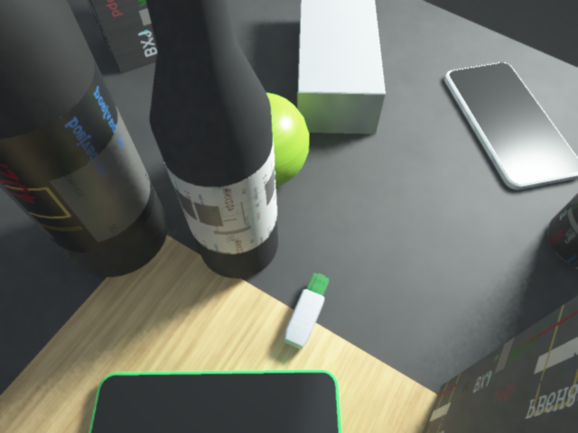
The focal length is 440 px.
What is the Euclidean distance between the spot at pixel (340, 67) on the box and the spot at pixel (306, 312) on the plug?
8.2 in.

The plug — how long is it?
2.1 in.

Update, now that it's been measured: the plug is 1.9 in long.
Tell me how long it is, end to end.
1.9 in.

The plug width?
0.6 in.

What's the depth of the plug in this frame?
10.7 in.

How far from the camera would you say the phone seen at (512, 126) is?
14.1 in.

